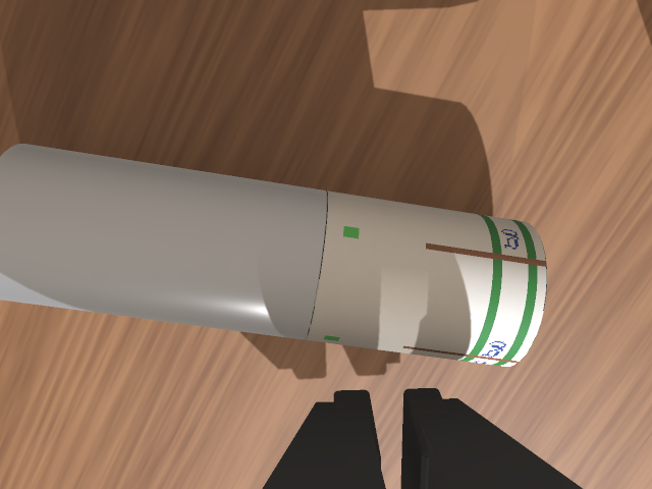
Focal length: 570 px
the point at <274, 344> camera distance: 9.5 centimeters
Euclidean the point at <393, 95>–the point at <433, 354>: 3.8 centimeters
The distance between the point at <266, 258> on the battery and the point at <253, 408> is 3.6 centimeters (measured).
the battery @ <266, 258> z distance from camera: 6.3 centimeters
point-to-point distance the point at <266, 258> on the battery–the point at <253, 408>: 3.6 centimeters
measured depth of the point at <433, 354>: 7.1 centimeters
